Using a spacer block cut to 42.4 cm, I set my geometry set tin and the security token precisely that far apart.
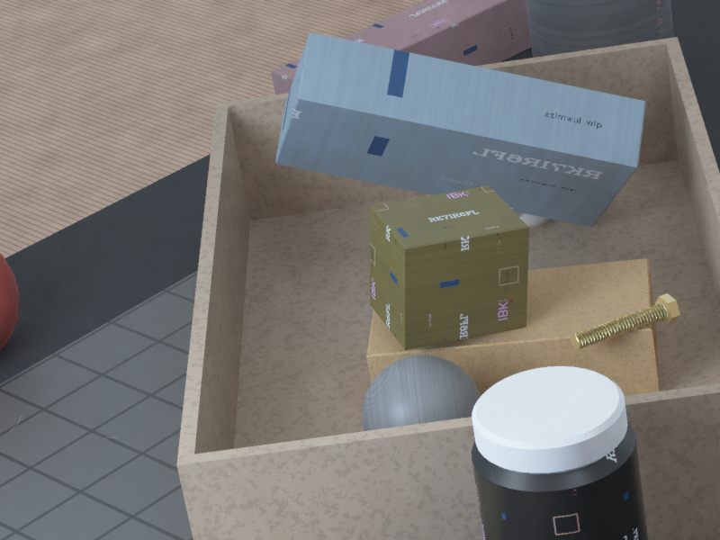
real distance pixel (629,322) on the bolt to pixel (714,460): 12.2 cm
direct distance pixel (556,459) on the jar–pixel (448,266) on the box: 20.7 cm
